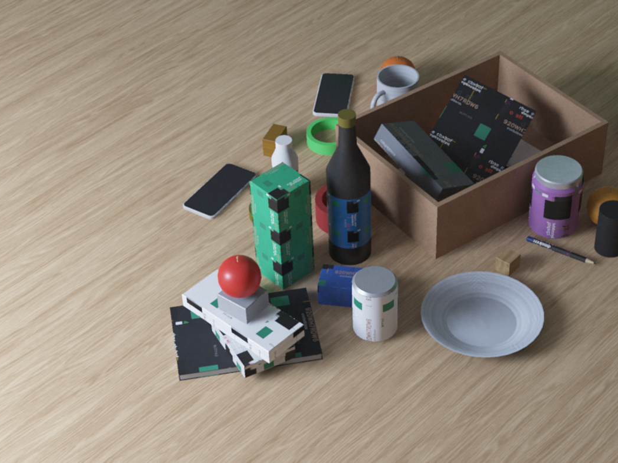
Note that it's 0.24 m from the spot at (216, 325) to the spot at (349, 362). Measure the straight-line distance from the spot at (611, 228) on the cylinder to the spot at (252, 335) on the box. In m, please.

0.7

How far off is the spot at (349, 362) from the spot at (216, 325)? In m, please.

0.24

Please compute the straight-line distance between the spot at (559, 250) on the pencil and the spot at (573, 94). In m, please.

0.52

